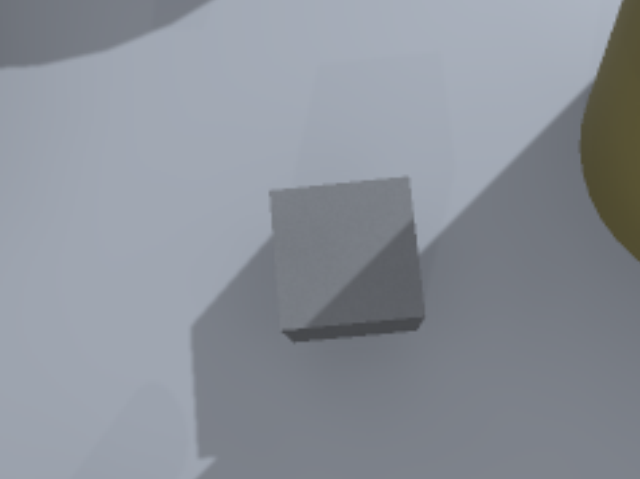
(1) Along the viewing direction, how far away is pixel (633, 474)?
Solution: 6.5 in.
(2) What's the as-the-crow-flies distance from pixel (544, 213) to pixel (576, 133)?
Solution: The distance is about 0.8 in.
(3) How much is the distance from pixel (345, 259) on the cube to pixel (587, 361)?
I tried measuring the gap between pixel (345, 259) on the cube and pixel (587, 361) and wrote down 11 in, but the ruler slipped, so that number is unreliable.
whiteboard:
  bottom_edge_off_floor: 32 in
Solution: 2.3 in or so.
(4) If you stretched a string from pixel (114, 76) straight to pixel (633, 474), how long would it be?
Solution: Roughly 5.5 in in a straight line.
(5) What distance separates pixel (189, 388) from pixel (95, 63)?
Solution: The distance is about 3 in.
